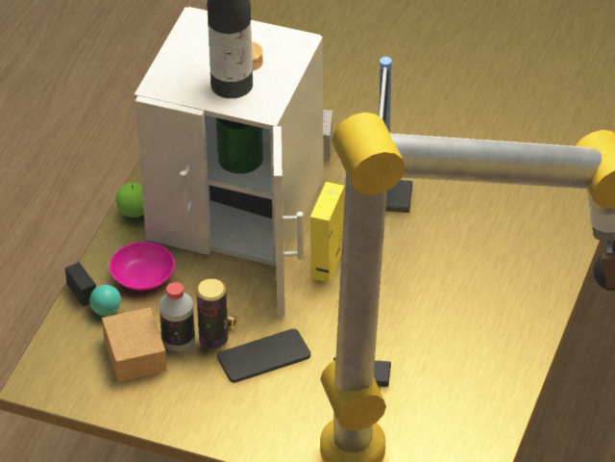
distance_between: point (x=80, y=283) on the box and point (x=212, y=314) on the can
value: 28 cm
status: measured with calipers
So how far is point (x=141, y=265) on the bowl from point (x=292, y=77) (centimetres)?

47 cm

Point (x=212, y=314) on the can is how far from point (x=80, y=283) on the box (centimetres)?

I get 28 cm.

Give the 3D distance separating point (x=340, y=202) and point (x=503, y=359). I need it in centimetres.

41 cm

